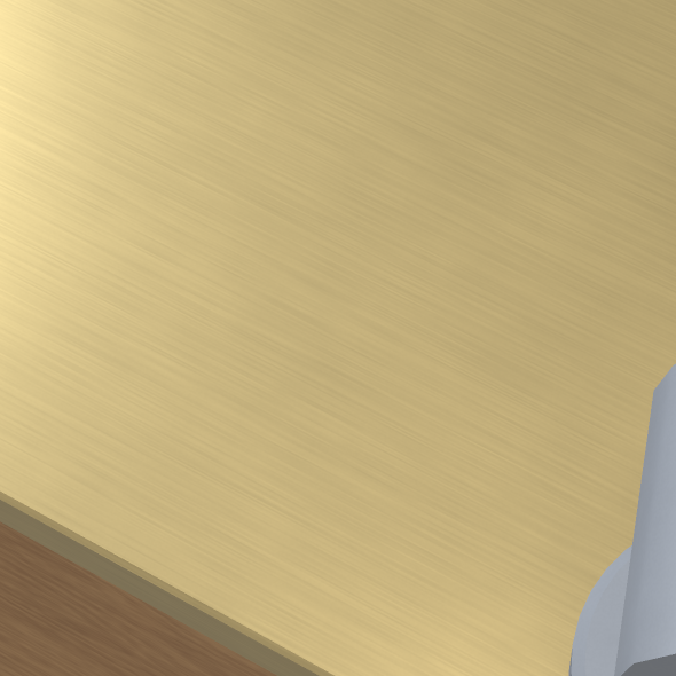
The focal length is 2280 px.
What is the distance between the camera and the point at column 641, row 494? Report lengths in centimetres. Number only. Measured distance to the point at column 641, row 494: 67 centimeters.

67

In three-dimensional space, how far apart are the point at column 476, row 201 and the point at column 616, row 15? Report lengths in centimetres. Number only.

10.4

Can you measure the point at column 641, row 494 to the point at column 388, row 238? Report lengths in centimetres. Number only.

23.1

